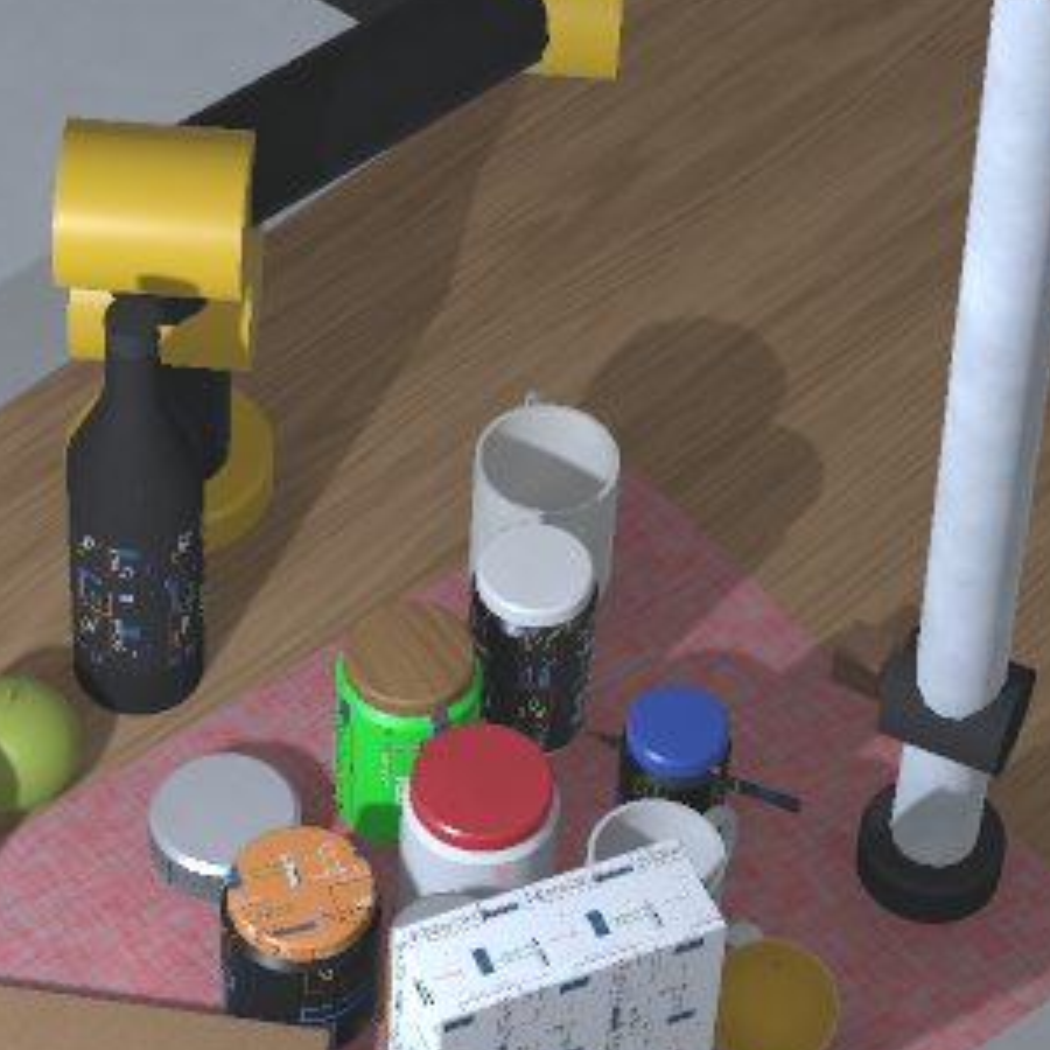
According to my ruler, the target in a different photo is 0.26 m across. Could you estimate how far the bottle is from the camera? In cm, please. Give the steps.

Actual size ≈ 7.3 cm
Opposite edges: (68, 508), (200, 505)
Size in pixels = √((200 − 68)² + (508 − 505)²) = 132 px
Focal length ≈ 4950 px
Depth = focal length × actual size ÷ size in pixels = 4950 × 7.3 ÷ 132 = 273.8 cm
